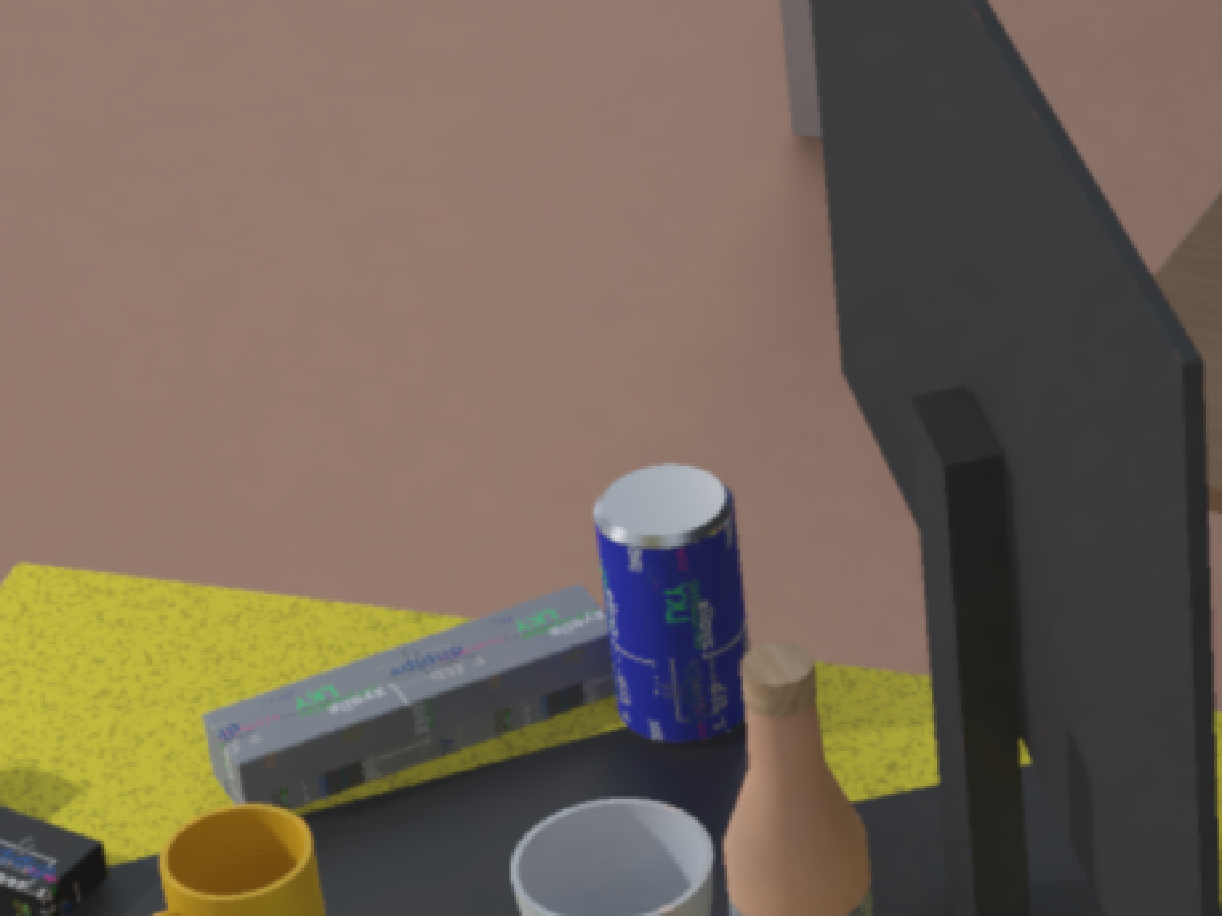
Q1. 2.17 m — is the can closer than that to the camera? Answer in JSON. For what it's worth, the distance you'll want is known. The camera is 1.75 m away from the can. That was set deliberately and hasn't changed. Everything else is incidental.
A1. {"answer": true}

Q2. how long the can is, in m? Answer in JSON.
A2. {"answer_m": 0.1}

